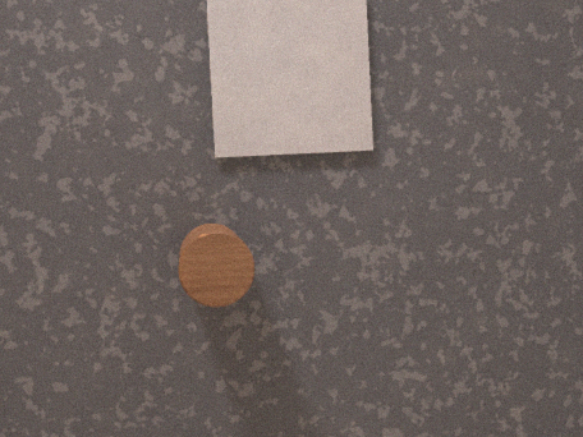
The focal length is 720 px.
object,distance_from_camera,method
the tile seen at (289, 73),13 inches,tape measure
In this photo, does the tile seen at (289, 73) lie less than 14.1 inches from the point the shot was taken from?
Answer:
Yes.
